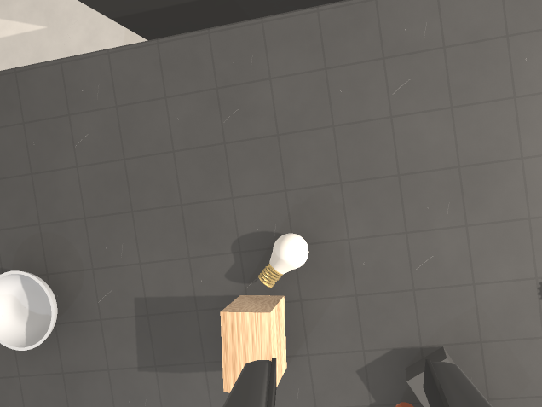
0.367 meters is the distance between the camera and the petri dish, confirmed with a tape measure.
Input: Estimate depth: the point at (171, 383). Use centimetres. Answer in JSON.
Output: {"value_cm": 48.3}
